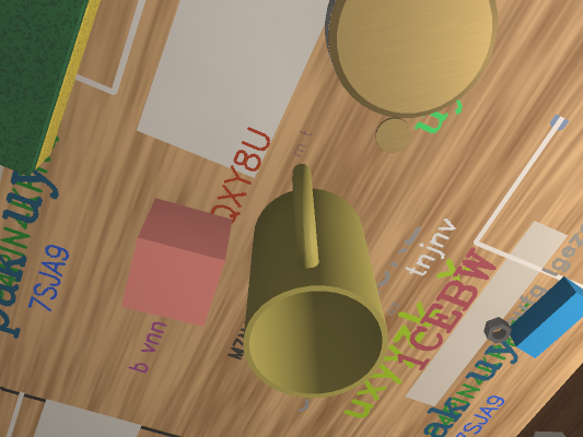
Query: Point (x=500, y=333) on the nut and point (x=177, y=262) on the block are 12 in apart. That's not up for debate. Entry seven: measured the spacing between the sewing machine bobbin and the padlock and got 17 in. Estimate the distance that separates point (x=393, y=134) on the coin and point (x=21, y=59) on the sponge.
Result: ~10.1 in
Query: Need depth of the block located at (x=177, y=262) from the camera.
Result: ~16.1 in
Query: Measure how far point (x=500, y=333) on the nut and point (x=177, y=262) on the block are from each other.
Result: 12 in
